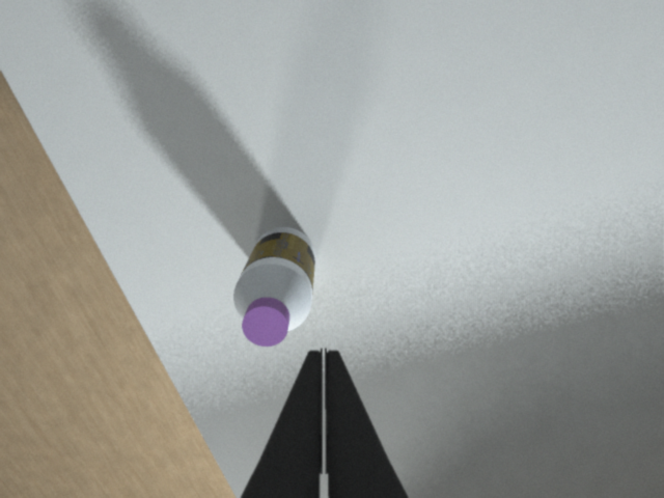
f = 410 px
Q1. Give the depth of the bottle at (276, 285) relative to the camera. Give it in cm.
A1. 27.9

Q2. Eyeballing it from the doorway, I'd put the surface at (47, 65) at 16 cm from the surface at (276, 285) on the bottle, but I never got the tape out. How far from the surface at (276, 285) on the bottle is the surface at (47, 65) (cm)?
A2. 25.3

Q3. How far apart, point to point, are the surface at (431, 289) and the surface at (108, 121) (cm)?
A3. 31.7

